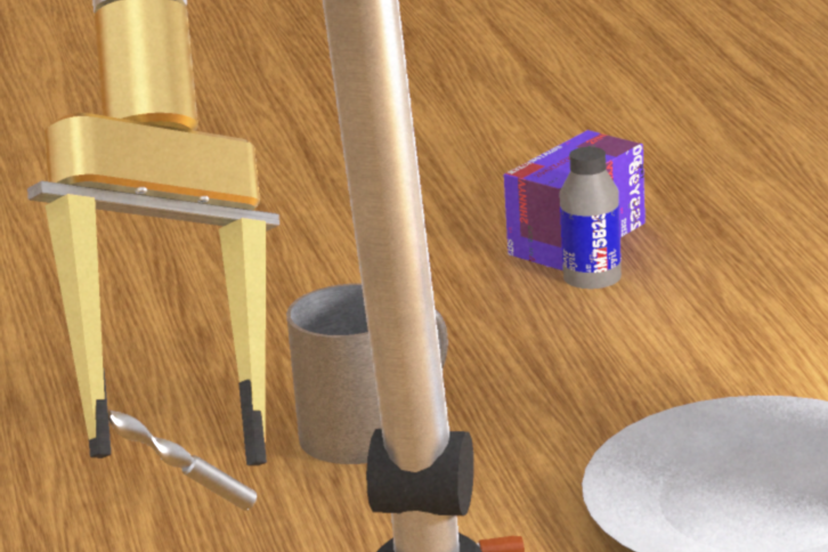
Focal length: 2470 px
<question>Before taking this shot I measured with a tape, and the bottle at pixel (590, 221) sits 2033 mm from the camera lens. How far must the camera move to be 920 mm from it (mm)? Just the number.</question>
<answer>1113</answer>
